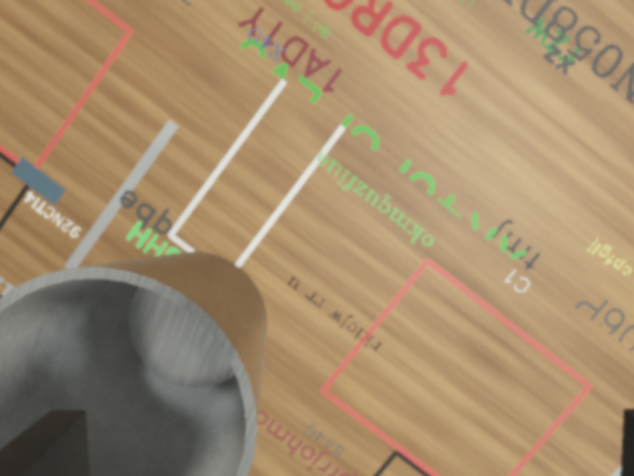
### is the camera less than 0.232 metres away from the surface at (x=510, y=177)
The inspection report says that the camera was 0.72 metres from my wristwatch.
no

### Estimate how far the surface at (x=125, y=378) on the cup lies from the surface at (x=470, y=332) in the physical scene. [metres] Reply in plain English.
It's about 0.139 metres.

